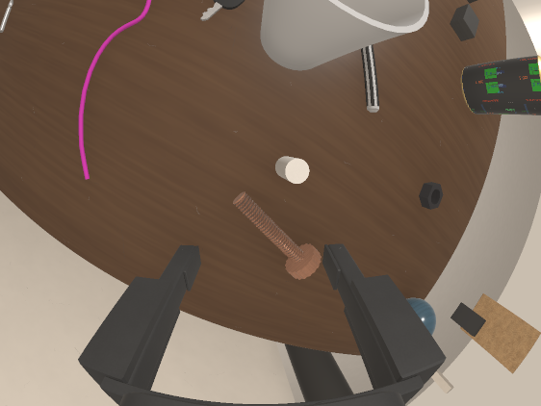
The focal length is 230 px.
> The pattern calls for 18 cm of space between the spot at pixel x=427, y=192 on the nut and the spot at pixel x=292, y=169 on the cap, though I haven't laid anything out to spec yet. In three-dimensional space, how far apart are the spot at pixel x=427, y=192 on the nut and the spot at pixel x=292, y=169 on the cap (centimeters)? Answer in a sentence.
The Euclidean distance from the spot at pixel x=427, y=192 on the nut to the spot at pixel x=292, y=169 on the cap measures 15.9 cm.
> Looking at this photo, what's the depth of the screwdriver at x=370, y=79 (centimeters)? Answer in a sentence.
Along the camera's viewing axis, the screwdriver at x=370, y=79 is 15.7 cm out.
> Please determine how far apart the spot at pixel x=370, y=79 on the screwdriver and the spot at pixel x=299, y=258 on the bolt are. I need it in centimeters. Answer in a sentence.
In the real scene, the spot at pixel x=370, y=79 on the screwdriver and the spot at pixel x=299, y=258 on the bolt are separated by 15.6 cm, point to point.
